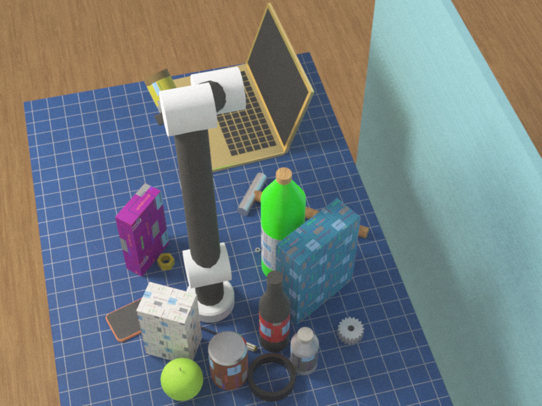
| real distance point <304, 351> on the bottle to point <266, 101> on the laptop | 0.7 m. |
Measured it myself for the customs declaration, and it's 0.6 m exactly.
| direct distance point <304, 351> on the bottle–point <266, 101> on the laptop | 0.6 m. |
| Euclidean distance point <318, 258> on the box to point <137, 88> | 0.7 m. |
